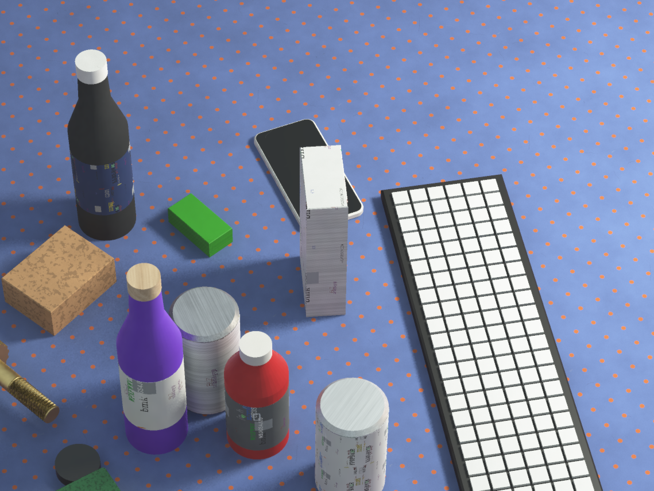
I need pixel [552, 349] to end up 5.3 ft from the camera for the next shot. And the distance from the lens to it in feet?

6.9 ft, roughly.

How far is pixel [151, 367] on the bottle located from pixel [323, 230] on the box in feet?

approx 0.8 ft

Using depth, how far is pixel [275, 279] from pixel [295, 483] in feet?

Estimated: 0.8 ft.

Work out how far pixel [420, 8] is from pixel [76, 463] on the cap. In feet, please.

The distance is about 2.4 ft.

